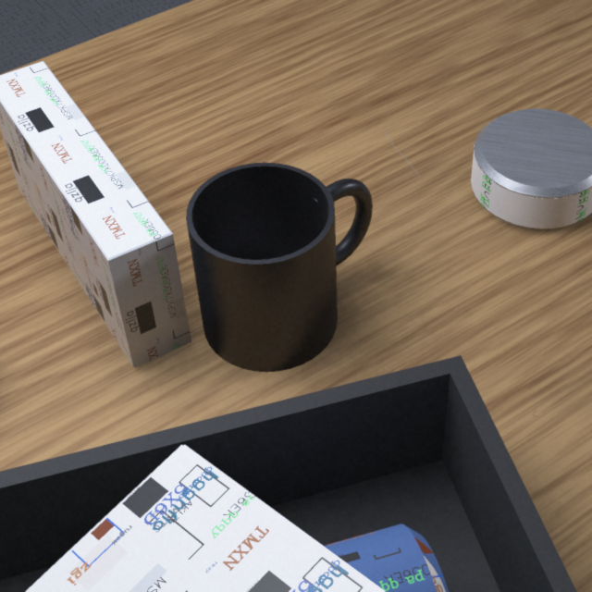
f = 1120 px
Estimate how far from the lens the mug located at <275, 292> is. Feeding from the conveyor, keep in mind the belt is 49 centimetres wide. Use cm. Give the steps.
Physical size: about 8.0 cm
Edge pixels: (192, 251), (336, 281)
Size in pixels = sqrt((336 - 192)^2 + (281 - 251)^2) = 147 px
Distance = focal length * physical size / size in pixels = 1120 * 8.0 / 147 = 61.0 cm
